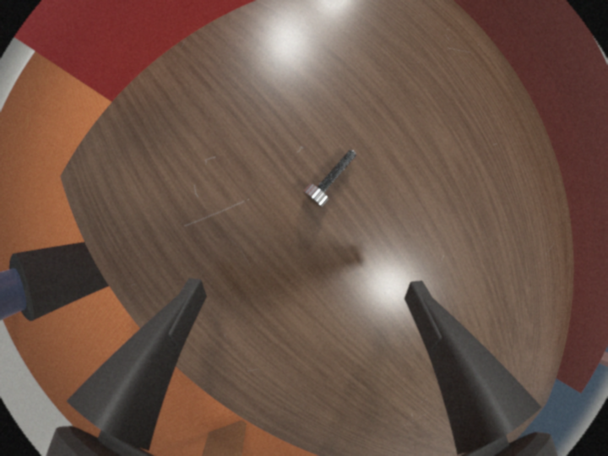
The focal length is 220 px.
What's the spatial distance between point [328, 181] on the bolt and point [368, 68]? ~10.1 centimeters
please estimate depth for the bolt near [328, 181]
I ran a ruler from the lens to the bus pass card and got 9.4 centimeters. I'd say 12.1 centimeters.
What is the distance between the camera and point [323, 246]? That's 13.2 centimeters.
